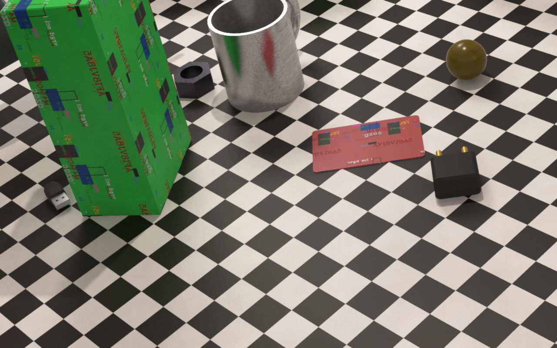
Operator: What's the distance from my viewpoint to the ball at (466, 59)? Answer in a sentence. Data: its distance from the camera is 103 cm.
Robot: The depth of the ball at (466, 59) is 103 cm.
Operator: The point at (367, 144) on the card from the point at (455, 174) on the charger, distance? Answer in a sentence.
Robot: The 3D distance between the point at (367, 144) on the card and the point at (455, 174) on the charger comes to 11.9 cm.
